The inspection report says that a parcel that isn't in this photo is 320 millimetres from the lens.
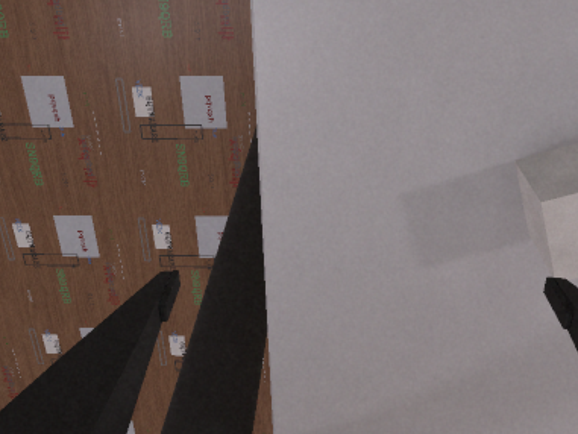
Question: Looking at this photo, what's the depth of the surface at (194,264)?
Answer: 1548 millimetres

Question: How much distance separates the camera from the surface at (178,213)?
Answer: 1478 millimetres

